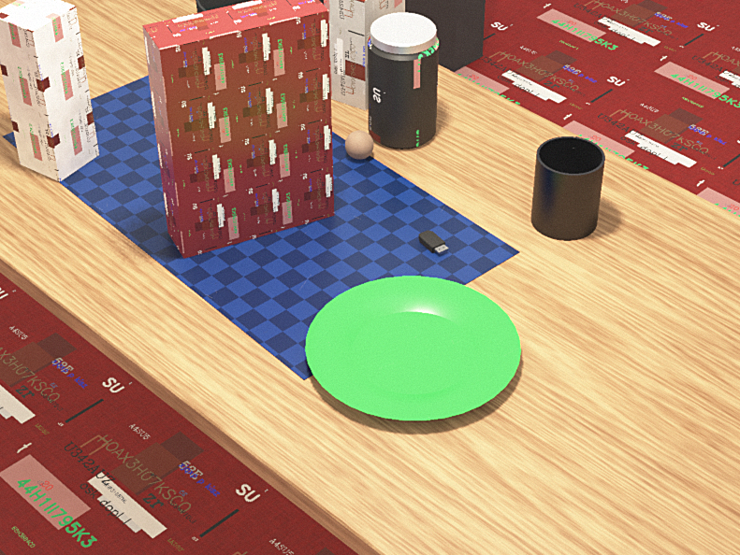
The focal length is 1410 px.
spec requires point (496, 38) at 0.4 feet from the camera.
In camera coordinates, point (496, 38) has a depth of 10.7 feet.
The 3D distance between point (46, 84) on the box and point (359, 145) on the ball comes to 1.3 feet.
